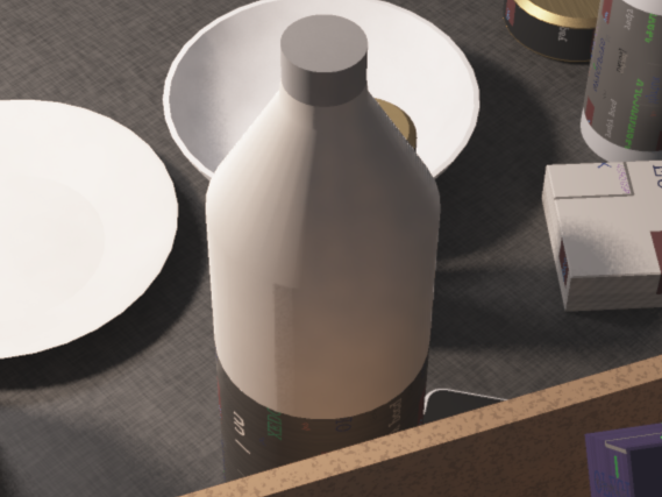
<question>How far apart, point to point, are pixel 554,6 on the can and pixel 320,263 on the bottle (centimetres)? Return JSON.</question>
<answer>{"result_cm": 46.3}</answer>
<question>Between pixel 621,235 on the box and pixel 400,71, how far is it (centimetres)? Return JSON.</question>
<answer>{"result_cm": 17.7}</answer>
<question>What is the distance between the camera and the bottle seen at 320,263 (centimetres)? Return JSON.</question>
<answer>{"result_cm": 60.1}</answer>
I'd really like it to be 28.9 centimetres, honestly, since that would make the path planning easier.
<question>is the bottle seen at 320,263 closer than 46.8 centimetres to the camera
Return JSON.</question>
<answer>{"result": false}</answer>
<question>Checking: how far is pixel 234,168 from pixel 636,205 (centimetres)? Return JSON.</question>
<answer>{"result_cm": 36.1}</answer>
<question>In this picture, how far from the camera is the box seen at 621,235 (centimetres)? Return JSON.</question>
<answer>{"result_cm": 90}</answer>
